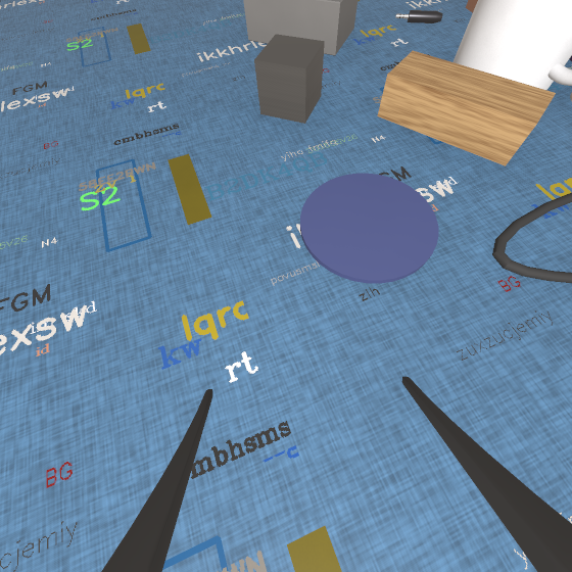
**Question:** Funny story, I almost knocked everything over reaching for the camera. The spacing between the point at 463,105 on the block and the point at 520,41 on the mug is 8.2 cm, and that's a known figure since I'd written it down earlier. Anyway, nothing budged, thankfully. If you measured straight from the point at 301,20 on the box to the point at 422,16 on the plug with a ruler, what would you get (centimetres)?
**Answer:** 14.1 cm

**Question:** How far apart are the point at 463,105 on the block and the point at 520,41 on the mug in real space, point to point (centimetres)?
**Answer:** 8.2 cm

